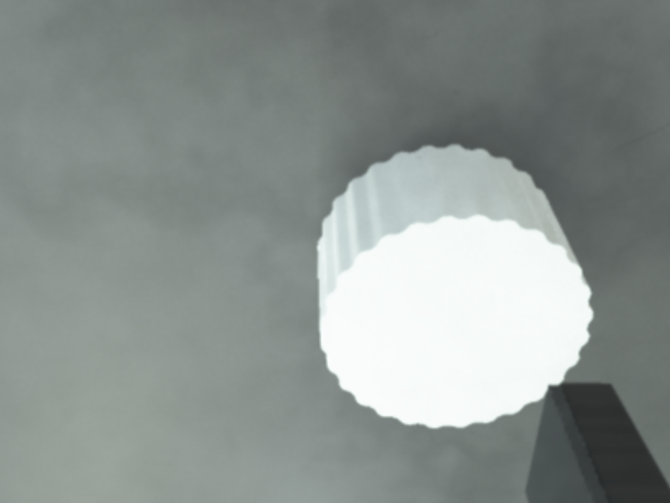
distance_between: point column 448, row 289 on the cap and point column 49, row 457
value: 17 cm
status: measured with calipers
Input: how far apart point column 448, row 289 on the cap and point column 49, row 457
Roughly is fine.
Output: 17 cm.
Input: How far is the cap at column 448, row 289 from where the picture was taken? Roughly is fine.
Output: About 22 cm.
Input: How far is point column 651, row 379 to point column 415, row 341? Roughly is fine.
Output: About 10 cm.
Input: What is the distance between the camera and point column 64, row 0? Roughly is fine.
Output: About 21 cm.
